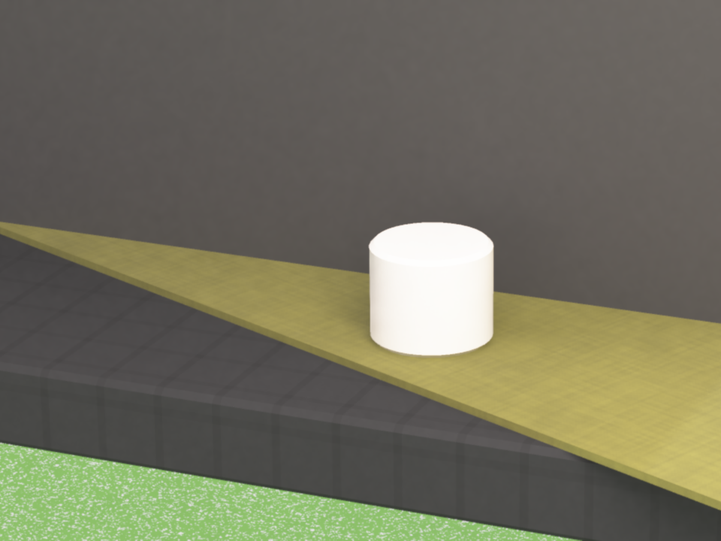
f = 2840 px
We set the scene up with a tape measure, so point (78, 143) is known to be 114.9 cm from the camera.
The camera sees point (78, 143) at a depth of 114.9 cm.
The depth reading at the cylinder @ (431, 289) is 101.6 cm.
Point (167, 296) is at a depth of 109.8 cm.
